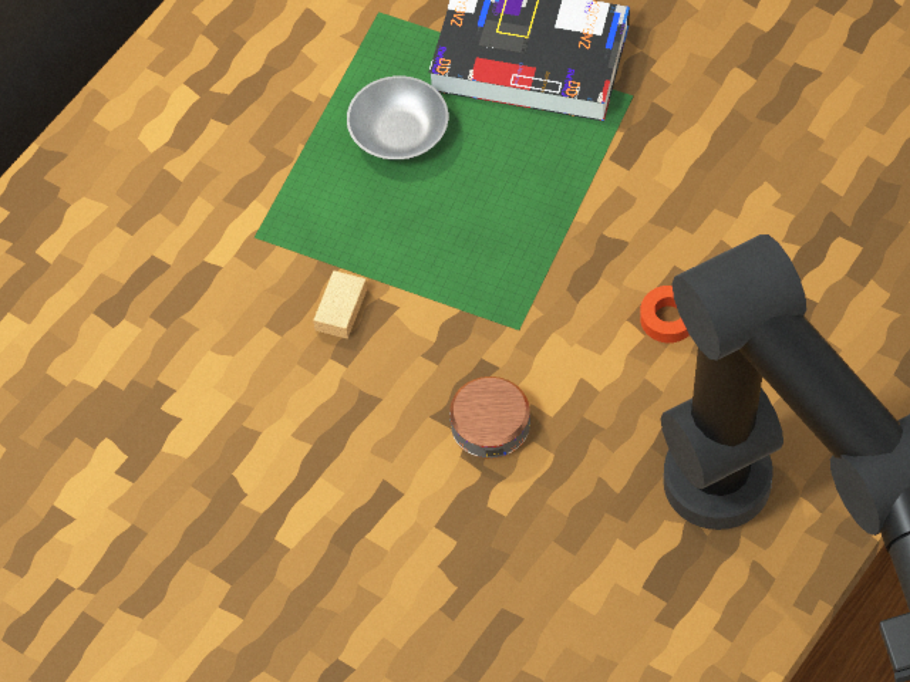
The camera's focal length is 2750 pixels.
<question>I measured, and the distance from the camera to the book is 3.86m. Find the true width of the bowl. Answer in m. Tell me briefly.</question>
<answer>0.14m wide.</answer>
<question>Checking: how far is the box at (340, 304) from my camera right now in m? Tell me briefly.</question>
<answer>3.68m from the camera.</answer>
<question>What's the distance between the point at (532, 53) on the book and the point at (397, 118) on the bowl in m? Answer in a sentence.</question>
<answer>It comes to 0.21m.</answer>
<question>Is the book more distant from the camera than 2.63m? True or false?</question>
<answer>true</answer>
